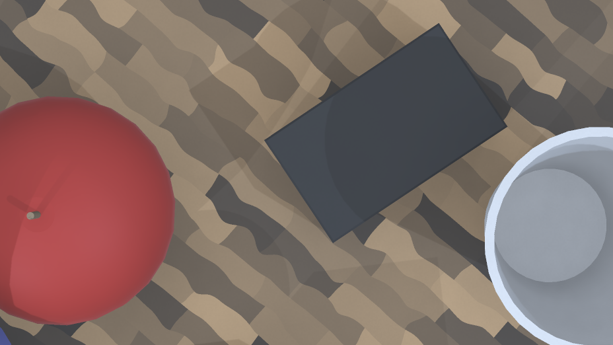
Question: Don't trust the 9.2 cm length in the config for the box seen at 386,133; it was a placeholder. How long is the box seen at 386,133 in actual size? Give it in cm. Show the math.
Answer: Depth ≈ 51.4 cm
Edges: (298, 191), (473, 74)
Size in the image = √((473 − 298)² + (191 − 74)²) = 211 px
Focal length ≈ 1410 px
True size = depth × size in the image ÷ focal length = 51.4 × 211 ÷ 1410 = 7.7 cm
